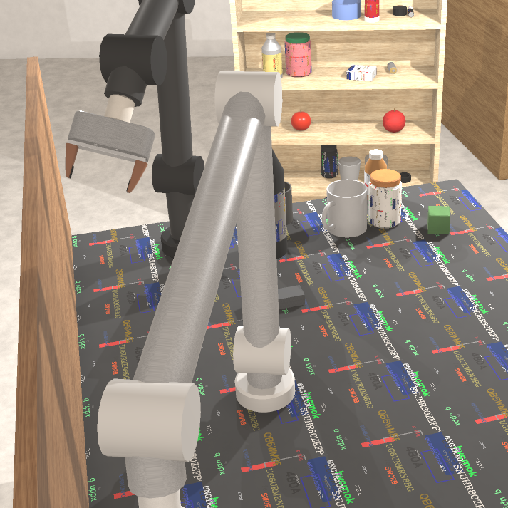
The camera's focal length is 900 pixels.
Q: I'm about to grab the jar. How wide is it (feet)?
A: 0.2 feet, roughly.
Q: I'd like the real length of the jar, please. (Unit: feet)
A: Roughly 0.4 feet at its longest.
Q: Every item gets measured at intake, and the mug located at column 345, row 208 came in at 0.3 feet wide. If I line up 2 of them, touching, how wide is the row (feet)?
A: It works out to 0.6 feet.
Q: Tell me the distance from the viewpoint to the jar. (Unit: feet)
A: Depth: 6.2 feet.
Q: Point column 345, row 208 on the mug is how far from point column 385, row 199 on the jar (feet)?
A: I get 0.3 feet.
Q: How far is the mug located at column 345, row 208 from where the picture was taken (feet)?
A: 6.1 feet.
